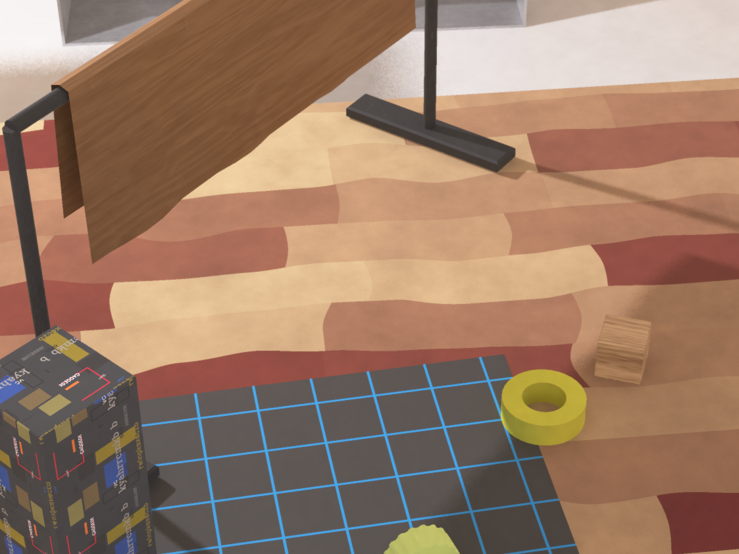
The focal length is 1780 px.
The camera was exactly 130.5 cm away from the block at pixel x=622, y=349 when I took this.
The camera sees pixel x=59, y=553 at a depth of 102.7 cm.
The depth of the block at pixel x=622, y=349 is 130.5 cm.
